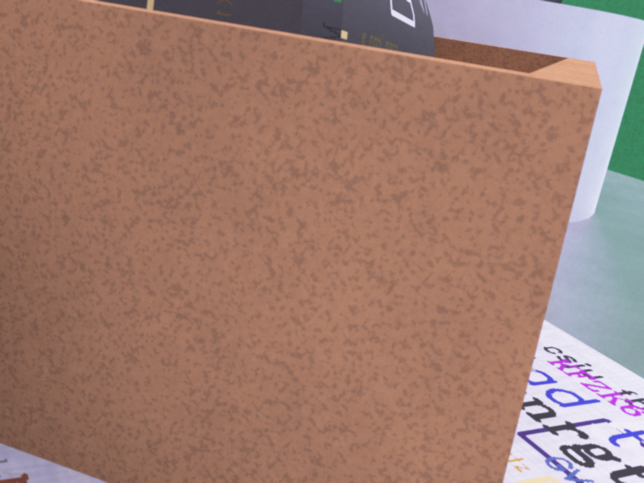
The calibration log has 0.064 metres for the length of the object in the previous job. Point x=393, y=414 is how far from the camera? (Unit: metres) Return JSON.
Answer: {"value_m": 0.106}
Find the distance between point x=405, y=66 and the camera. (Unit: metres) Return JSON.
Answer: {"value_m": 0.095}
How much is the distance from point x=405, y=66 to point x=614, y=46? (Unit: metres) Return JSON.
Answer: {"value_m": 0.275}
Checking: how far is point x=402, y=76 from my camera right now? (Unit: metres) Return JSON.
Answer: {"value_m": 0.095}
